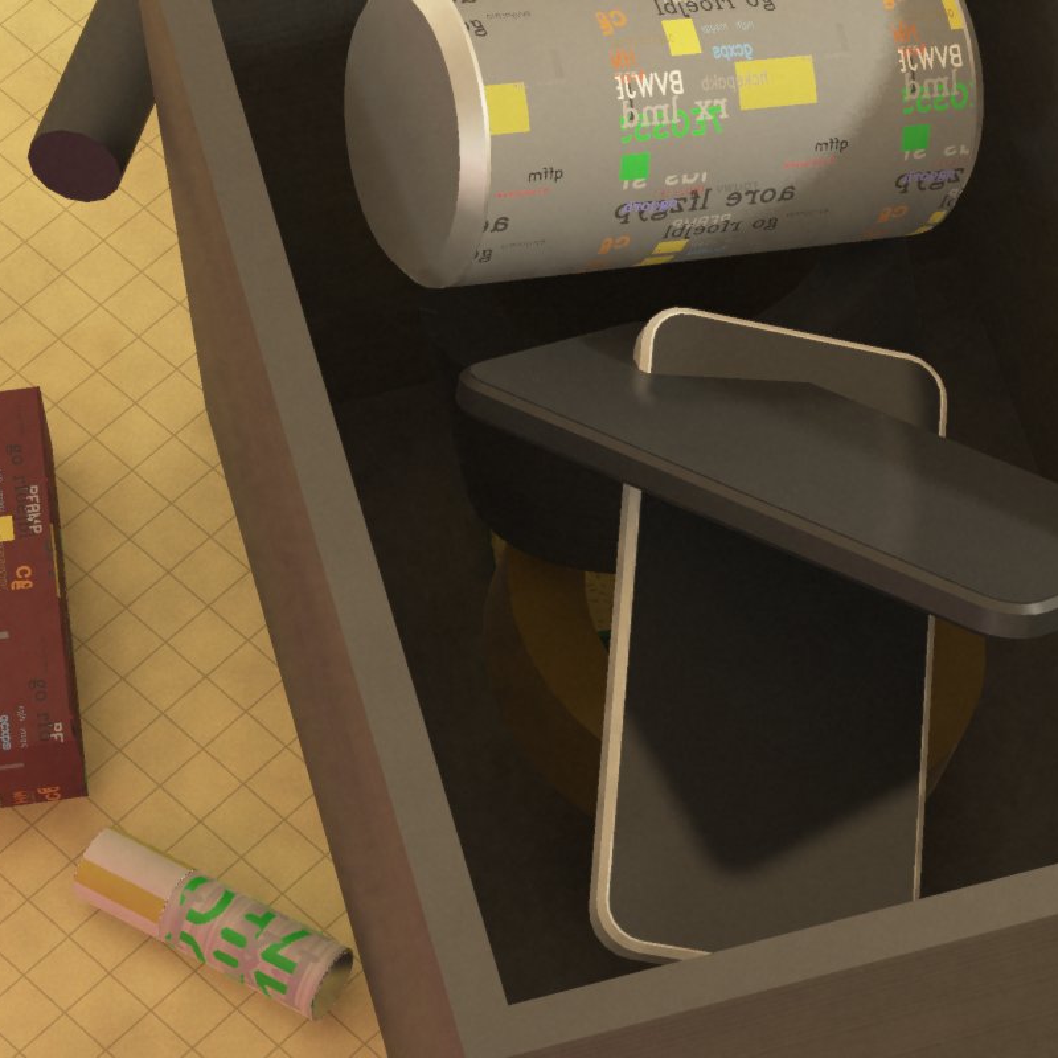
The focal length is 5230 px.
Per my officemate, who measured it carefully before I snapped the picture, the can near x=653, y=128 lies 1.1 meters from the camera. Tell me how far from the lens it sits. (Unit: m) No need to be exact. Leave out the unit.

1.1

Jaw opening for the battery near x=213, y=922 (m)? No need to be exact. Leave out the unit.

0.02

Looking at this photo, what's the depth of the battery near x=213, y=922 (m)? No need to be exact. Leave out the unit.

1.22

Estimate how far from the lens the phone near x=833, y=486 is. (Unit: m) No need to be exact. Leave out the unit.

1.07

